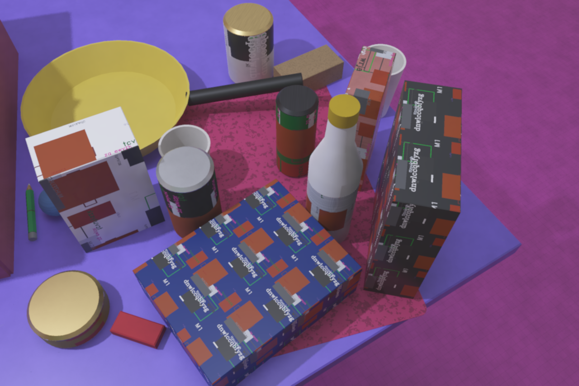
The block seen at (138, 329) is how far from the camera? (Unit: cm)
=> Its depth is about 59.5 centimeters.
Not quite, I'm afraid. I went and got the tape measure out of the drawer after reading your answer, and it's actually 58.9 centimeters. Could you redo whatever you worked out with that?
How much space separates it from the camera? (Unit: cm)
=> That's 58.9 centimeters.
